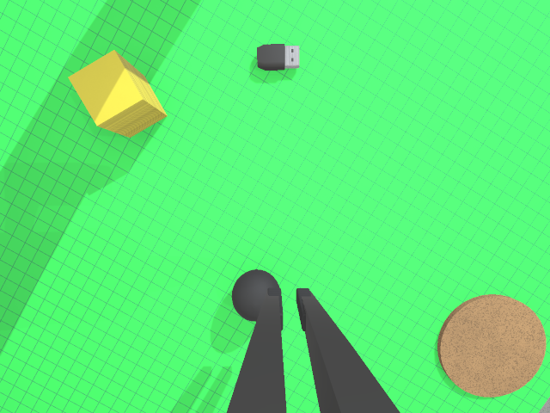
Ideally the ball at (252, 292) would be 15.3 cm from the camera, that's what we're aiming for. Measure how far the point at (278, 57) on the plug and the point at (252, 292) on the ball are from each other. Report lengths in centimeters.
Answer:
18.6 cm
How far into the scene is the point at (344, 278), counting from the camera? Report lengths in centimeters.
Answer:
The point at (344, 278) sits about 21.3 cm away.
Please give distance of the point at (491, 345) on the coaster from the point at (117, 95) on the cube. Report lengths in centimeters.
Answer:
Straight line: 37.1 cm.
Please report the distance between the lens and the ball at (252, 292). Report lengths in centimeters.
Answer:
I'd say 17.5 cm.
